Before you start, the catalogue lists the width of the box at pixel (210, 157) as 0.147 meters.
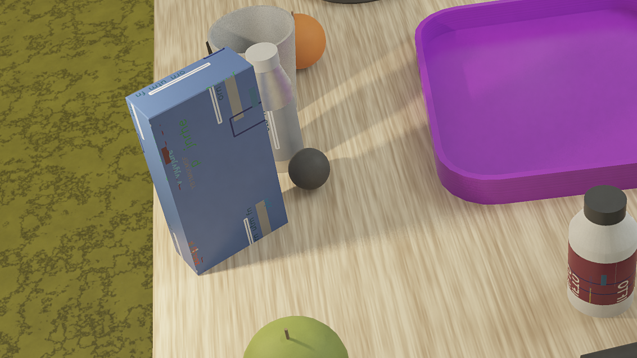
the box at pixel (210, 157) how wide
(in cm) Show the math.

Actual size ≈ 14.7 cm (as stated)
Answer: 14.7 cm
